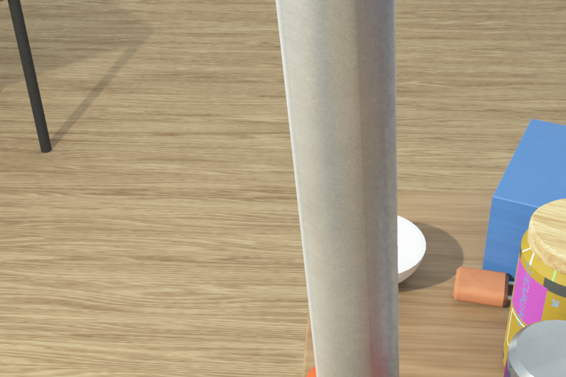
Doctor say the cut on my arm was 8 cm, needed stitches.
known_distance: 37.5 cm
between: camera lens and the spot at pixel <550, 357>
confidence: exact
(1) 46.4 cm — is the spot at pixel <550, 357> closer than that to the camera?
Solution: yep
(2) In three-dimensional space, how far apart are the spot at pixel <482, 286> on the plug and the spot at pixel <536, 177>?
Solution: 7.8 cm
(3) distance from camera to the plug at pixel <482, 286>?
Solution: That's 53.7 cm.
